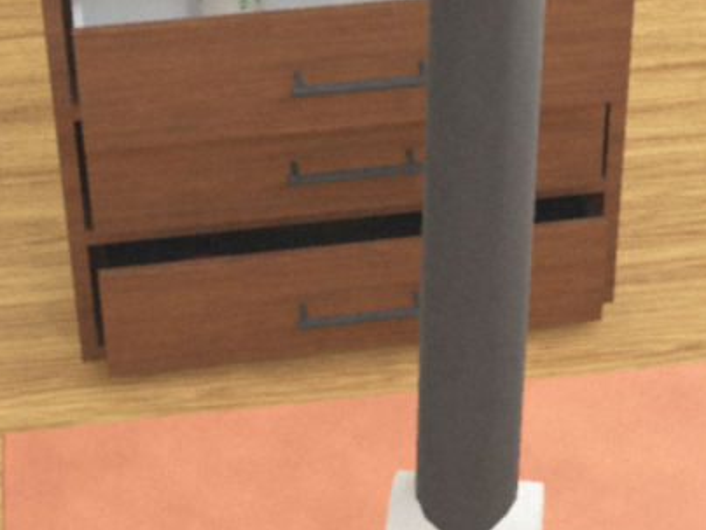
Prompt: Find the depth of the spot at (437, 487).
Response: 1.022 m.

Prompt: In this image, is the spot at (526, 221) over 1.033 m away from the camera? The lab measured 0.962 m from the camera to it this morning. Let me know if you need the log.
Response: Nope.

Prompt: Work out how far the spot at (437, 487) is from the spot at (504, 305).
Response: 0.1 m.

